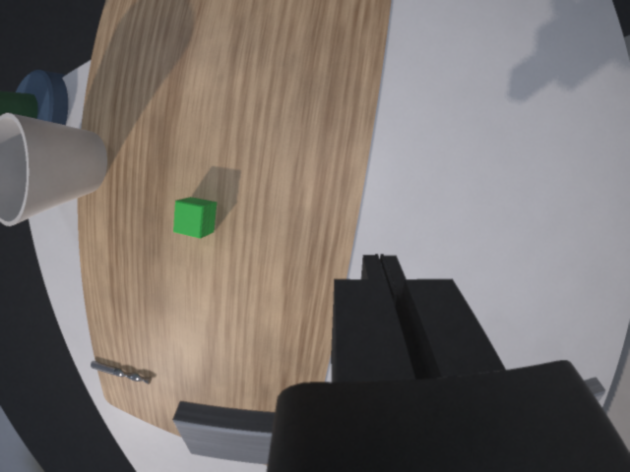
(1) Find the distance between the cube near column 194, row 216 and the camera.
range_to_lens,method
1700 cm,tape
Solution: It looks closer to 19.9 cm, so I'd double-check that 1700 cm.
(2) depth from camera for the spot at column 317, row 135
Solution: approx. 19.7 cm
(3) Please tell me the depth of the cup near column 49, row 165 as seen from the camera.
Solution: approx. 15.8 cm
